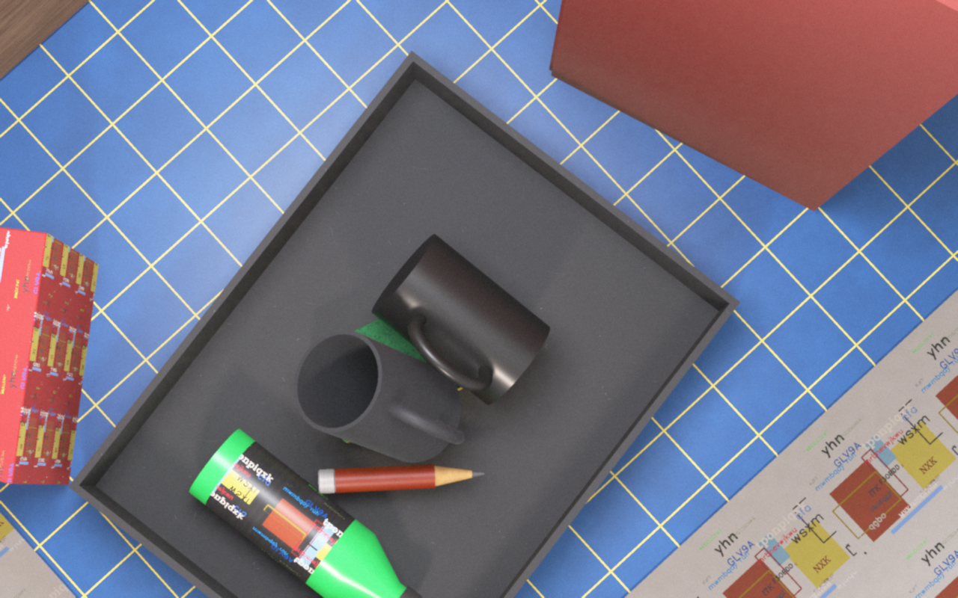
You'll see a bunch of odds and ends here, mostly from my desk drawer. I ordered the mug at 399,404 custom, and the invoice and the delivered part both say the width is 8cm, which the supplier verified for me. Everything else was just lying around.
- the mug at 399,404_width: 8cm
